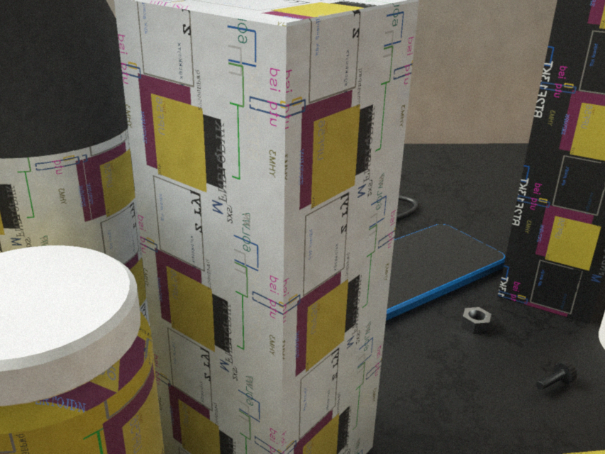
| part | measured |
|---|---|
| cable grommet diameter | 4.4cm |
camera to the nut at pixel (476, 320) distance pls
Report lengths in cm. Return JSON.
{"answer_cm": 38.2}

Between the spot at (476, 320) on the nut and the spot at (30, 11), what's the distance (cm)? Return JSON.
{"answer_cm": 29.2}

